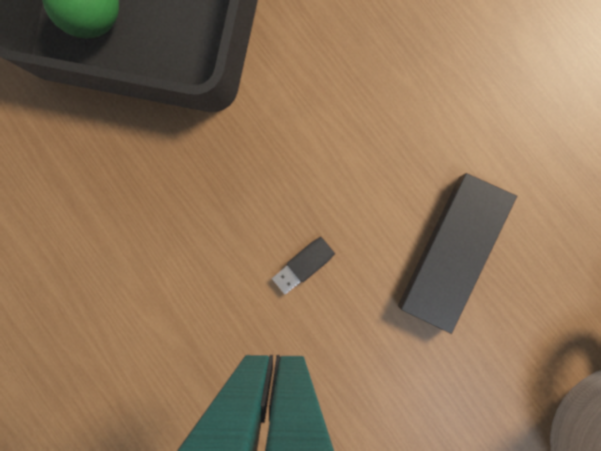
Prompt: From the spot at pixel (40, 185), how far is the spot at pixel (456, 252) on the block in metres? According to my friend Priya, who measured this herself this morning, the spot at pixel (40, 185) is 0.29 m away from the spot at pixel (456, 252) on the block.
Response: 0.29 m

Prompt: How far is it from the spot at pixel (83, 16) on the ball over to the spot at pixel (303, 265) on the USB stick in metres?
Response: I get 0.211 m.

